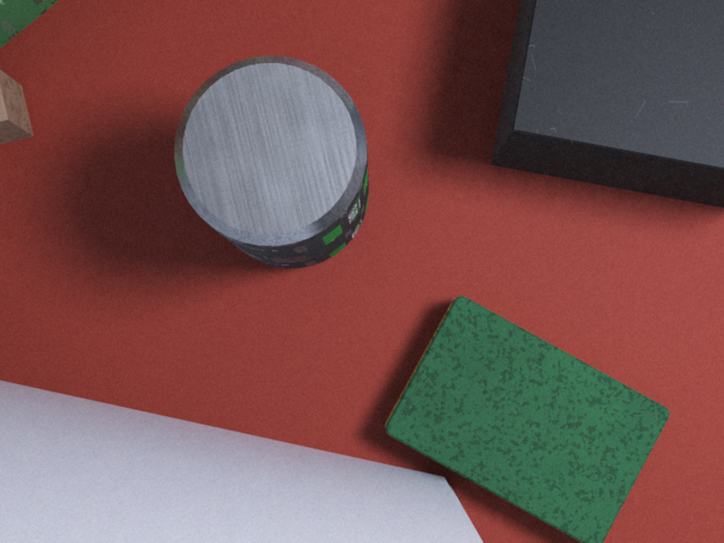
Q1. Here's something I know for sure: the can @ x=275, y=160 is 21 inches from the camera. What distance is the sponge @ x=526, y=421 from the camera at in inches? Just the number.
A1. 25

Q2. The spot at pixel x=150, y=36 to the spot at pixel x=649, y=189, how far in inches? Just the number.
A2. 14

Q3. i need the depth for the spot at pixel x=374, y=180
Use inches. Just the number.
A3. 27

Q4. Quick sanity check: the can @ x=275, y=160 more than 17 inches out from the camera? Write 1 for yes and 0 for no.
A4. 1

